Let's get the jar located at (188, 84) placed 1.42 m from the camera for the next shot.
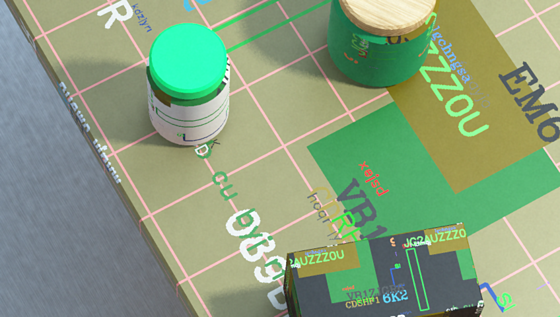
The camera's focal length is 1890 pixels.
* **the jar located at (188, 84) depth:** 1.35 m
